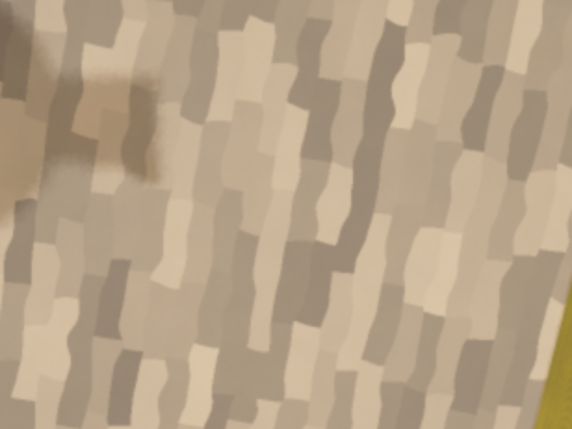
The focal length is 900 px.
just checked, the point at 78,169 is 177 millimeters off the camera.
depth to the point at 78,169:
177 millimeters
